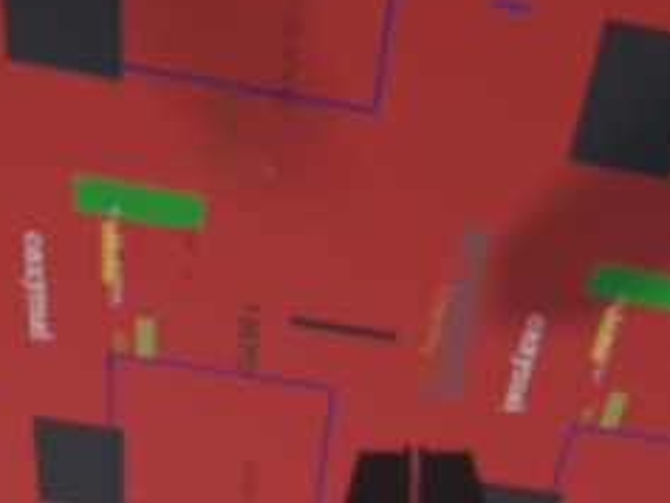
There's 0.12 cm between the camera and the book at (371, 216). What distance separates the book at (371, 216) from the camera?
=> Roughly 0.12m. The 0.12 cm figure must have the wrong number or unit.
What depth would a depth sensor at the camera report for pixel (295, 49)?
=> About 0.112m
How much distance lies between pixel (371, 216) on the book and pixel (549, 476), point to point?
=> About 0.06m
